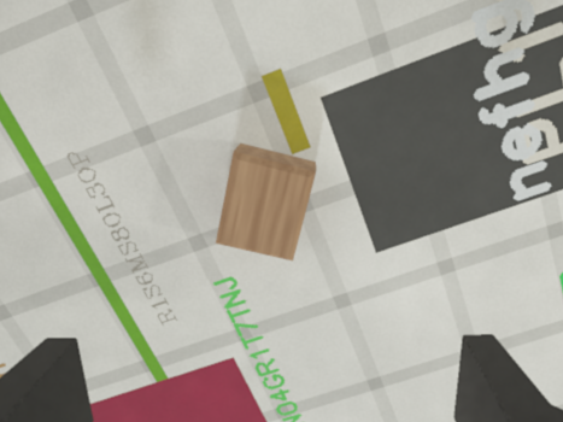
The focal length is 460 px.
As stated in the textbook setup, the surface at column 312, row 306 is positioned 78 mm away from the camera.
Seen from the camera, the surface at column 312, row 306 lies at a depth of 78 mm.
